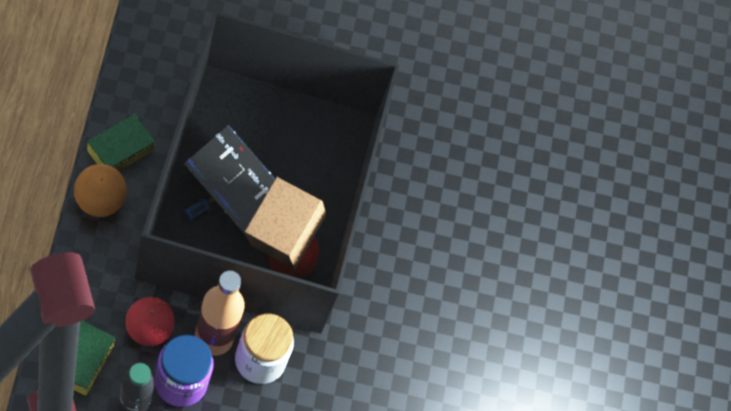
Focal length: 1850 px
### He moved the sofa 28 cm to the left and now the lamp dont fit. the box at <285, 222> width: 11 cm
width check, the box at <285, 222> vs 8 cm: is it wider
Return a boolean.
True

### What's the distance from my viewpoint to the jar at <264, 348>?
About 313 cm

